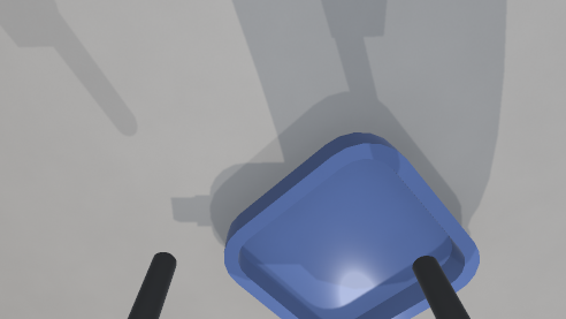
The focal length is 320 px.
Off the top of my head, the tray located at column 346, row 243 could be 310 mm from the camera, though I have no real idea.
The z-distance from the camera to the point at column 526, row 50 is 147 mm.
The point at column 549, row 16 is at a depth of 142 mm.
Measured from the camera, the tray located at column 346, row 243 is 180 mm away.
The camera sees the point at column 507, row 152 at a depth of 166 mm.
